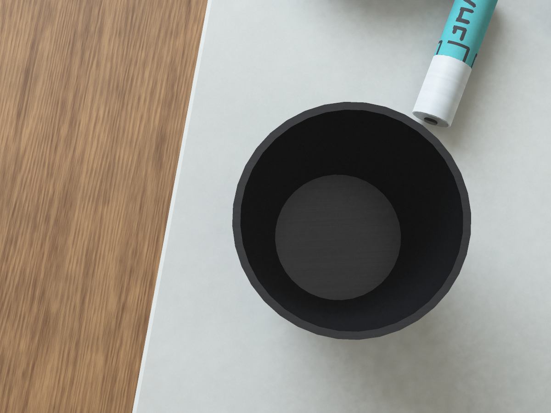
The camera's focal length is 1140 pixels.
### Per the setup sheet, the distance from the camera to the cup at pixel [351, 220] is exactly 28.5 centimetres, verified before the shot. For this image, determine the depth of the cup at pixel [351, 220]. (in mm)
Measured from the camera, the cup at pixel [351, 220] is 285 mm away.

